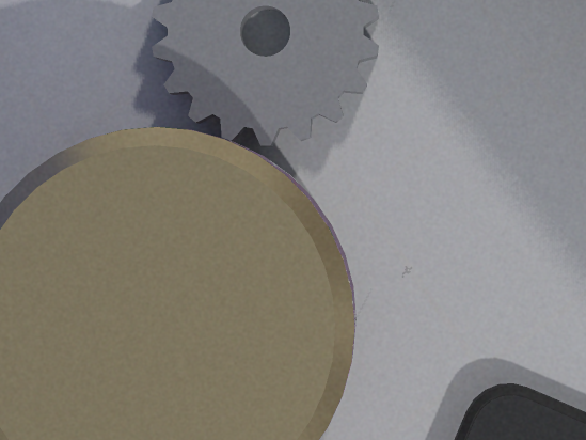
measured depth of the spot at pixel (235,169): 39 cm
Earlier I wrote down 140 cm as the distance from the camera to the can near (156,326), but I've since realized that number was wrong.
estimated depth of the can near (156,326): 39 cm
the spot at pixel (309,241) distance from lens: 39 cm
